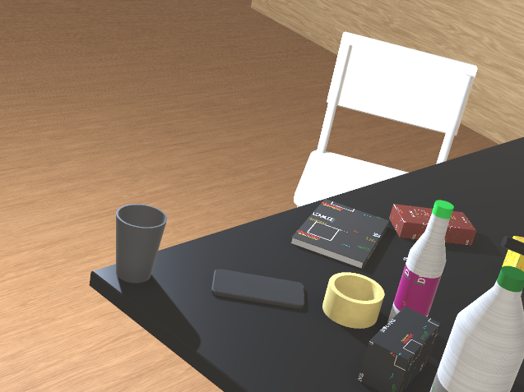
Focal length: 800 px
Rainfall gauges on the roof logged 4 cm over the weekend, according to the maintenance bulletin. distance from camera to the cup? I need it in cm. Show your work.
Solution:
True size ≈ 12.3 cm
Edge pixels: (141, 205), (141, 282)
Size in the image = 282 - 205 = 77 px
Distance = focal length * true size / size in the image = 800 * 12.3 / 77 = 127.8 cm
